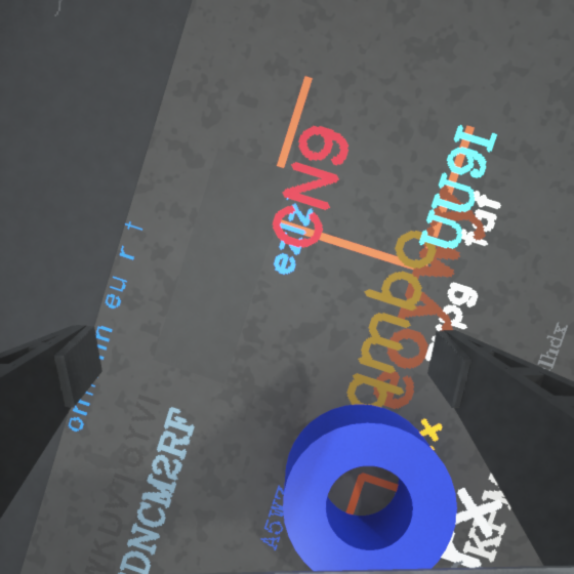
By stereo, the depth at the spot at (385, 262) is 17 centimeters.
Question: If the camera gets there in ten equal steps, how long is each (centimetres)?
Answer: 1.7 centimeters

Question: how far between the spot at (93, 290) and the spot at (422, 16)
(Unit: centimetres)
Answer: 20.7 centimeters

